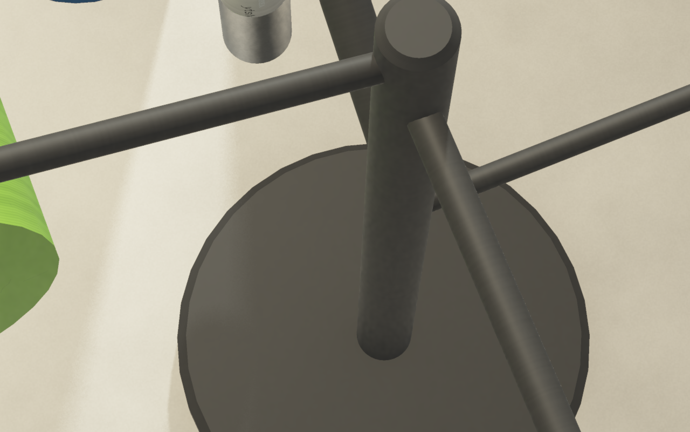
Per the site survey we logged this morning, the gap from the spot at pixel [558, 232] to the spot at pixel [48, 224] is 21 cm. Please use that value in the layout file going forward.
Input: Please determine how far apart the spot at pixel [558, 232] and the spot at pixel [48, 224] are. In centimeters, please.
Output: 21 cm.
